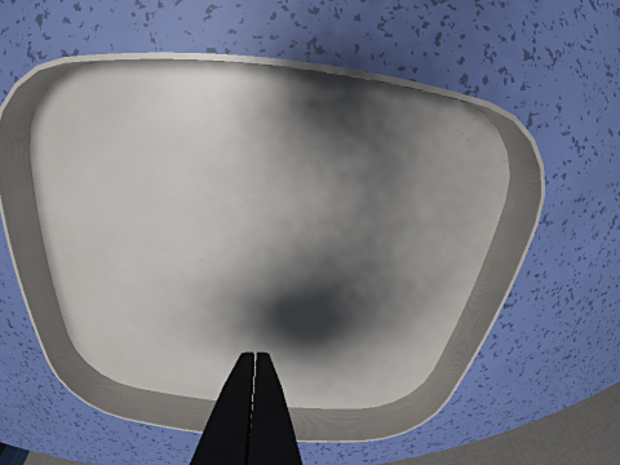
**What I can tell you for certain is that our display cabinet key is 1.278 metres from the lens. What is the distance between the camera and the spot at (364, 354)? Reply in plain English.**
Roughly 0.193 metres.

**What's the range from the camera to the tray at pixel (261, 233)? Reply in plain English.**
About 0.154 metres.

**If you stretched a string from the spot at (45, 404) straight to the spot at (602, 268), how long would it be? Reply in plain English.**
Straight line: 0.447 metres.

